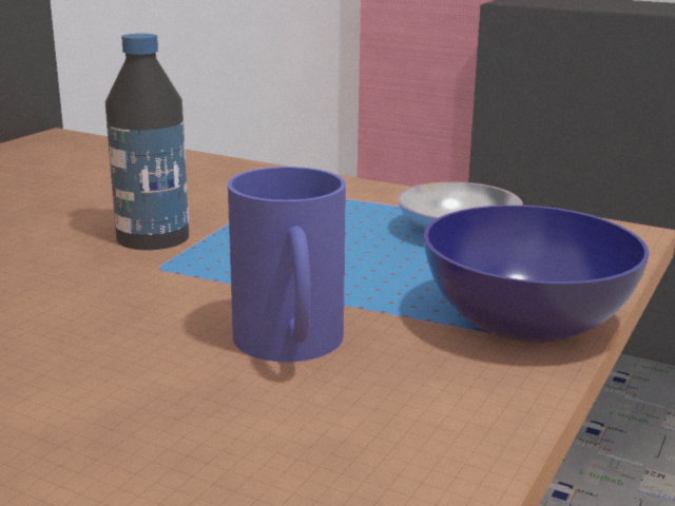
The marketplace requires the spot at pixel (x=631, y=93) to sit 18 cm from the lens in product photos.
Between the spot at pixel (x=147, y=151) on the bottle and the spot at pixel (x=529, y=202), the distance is 163 cm.
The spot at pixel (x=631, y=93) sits 207 cm from the camera.
